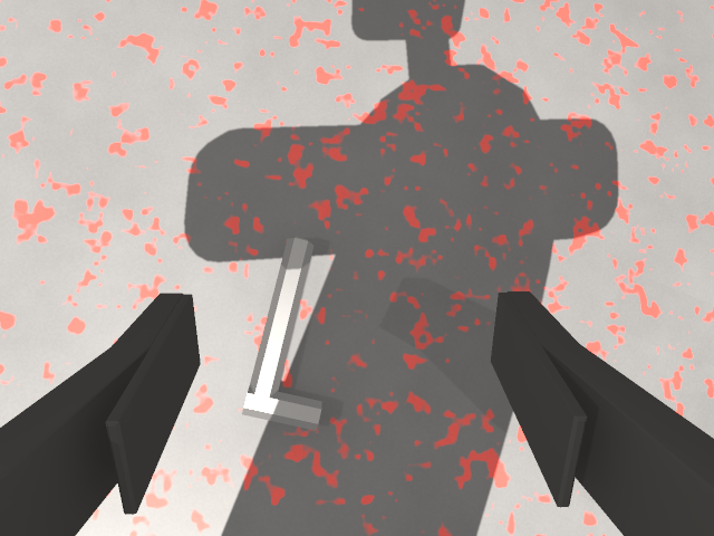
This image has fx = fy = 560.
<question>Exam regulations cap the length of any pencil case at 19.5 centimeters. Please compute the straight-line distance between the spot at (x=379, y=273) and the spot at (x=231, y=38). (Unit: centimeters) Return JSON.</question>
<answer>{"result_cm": 9.9}</answer>
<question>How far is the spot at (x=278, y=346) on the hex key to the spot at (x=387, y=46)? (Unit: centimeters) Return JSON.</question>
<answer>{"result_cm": 11.8}</answer>
